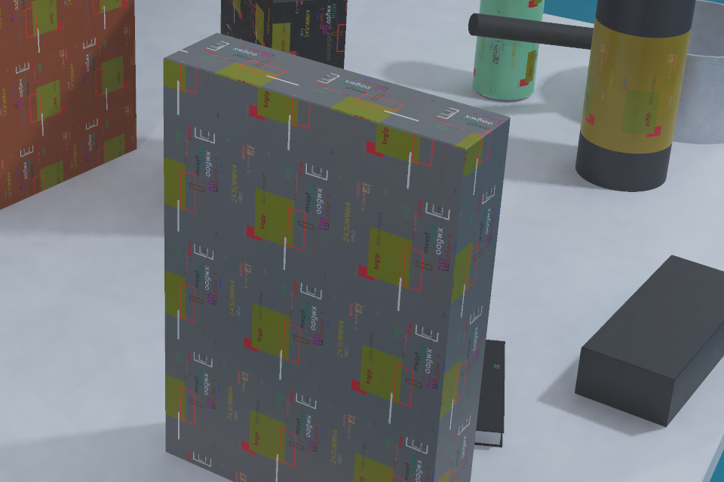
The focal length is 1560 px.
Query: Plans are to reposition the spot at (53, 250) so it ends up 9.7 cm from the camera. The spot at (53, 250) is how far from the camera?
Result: 131.1 cm
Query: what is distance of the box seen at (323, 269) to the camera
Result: 93.1 cm
